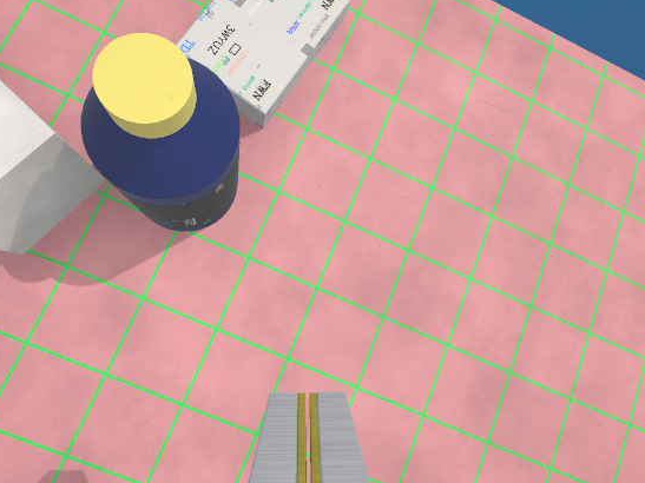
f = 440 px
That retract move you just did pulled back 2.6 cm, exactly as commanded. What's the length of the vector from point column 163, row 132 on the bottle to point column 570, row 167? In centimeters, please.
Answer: Roughly 27.8 cm.
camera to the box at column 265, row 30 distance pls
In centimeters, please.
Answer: 25.5 cm or so.
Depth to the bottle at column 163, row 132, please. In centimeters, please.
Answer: About 14.4 cm.
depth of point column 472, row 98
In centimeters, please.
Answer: Looks like 30.2 cm.
